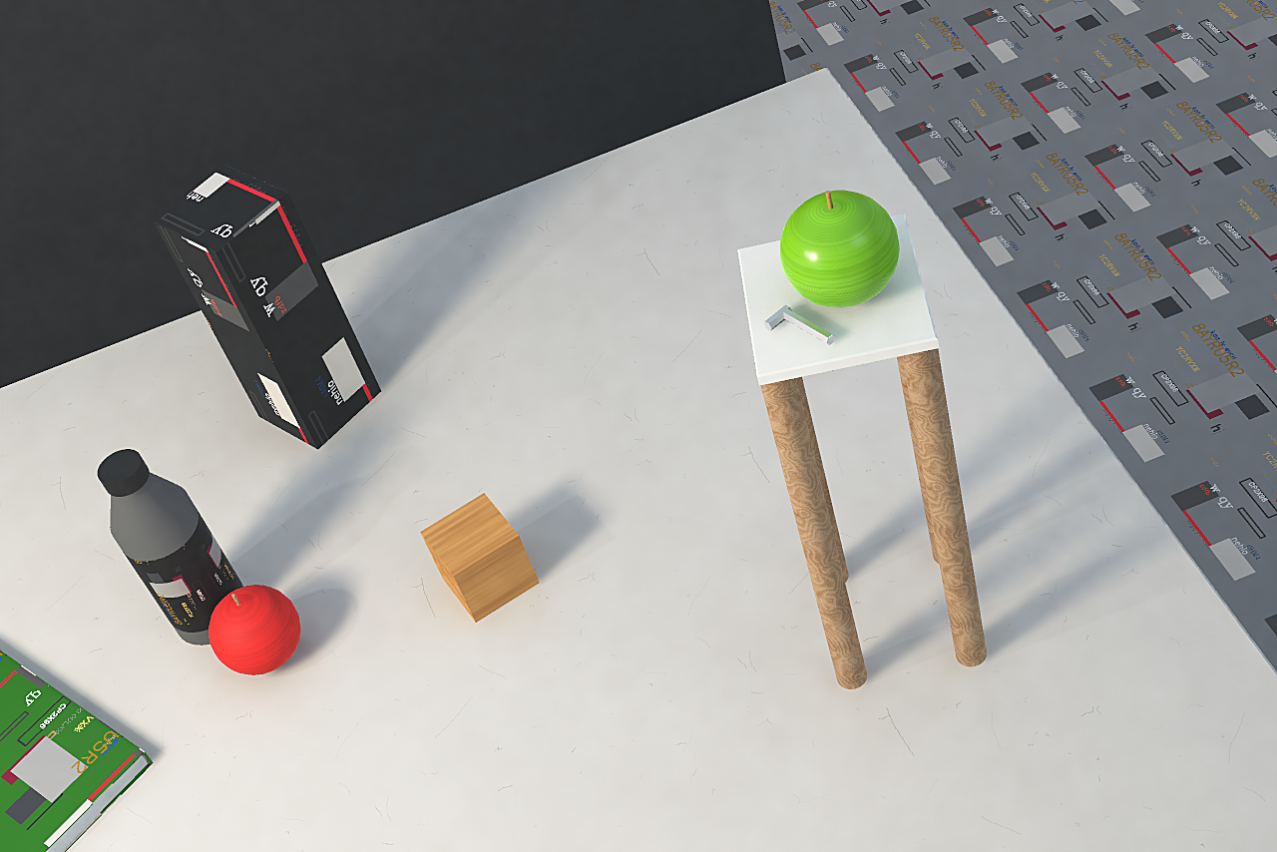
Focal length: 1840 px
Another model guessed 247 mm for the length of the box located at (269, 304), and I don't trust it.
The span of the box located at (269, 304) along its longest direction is 213 mm.
